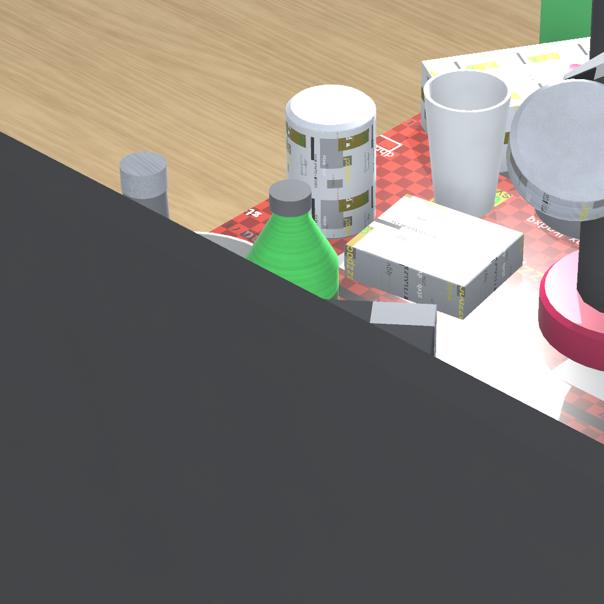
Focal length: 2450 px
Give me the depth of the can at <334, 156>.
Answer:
1.99 metres.
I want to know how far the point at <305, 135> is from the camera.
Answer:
1.98 metres.
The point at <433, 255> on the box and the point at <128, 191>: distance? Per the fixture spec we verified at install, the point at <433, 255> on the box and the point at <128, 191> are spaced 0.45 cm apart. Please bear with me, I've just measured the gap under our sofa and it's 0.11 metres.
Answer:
0.45 cm can't be right. It looks like about 0.45 metres.
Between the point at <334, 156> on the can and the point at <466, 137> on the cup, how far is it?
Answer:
0.11 metres.
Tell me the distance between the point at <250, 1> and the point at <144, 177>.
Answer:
2.6 metres.
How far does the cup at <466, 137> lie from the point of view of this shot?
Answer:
2 metres.
